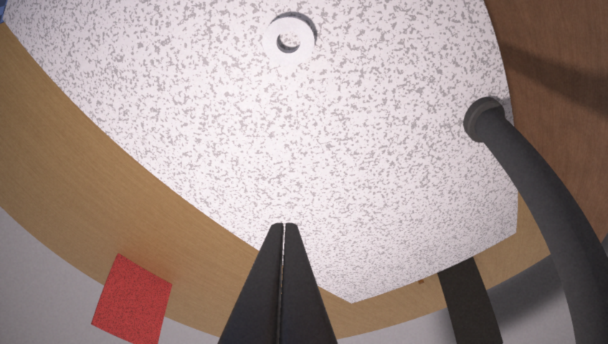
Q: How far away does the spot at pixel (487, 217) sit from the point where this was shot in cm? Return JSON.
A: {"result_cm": 59.7}
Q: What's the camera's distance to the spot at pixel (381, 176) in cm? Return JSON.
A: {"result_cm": 49.2}
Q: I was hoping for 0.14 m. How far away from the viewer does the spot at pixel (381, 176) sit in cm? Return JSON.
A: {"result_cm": 49.2}
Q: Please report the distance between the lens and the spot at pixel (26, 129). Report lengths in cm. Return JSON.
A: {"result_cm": 118.9}
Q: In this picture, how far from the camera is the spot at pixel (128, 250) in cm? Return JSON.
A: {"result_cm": 216.8}
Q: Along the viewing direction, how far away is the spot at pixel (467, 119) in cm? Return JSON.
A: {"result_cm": 39.2}
